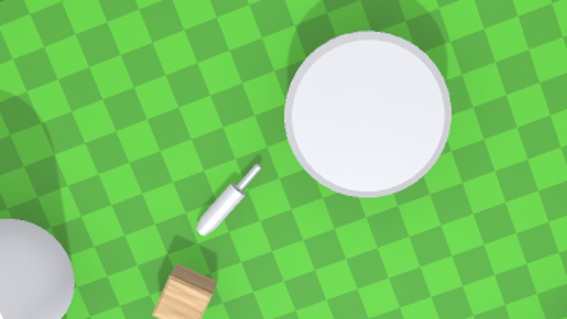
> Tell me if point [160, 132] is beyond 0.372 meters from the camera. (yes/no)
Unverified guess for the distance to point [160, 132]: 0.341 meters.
Yes.
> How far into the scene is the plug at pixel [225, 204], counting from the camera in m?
0.451 meters.
